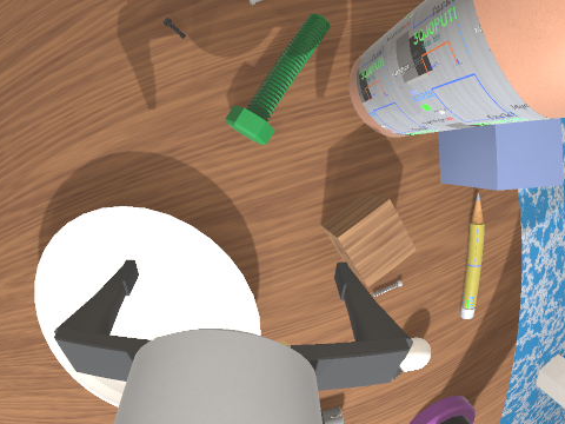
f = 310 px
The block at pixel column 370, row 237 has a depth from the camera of 0.169 metres.
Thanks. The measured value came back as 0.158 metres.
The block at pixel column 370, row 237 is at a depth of 0.158 metres.
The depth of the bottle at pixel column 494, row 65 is 0.069 metres.
